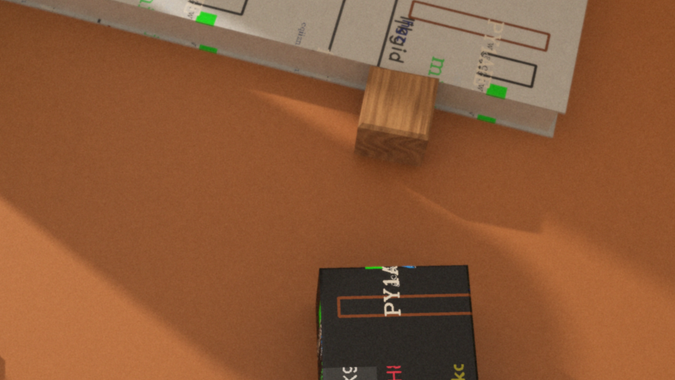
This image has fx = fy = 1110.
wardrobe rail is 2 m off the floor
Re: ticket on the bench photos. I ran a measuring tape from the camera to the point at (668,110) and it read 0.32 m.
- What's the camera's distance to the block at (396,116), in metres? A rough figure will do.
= 0.29
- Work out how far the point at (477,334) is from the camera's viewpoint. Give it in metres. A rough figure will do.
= 0.29
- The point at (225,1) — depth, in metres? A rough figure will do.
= 0.31
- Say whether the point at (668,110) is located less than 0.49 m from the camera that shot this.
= yes
